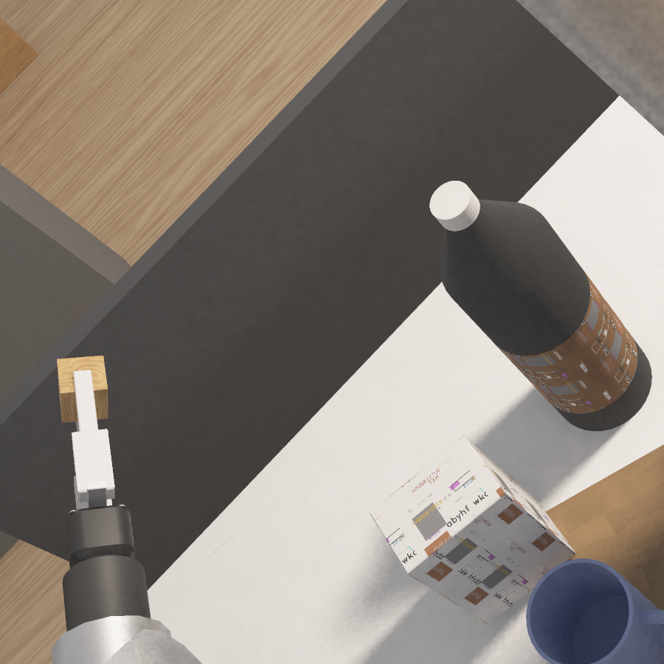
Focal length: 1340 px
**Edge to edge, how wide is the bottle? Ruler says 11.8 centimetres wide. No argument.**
11.8 centimetres wide.

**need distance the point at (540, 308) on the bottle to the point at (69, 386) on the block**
Straight line: 47.8 centimetres.

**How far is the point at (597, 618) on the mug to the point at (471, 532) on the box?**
I get 20.3 centimetres.

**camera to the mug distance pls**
The depth is 145.8 centimetres.

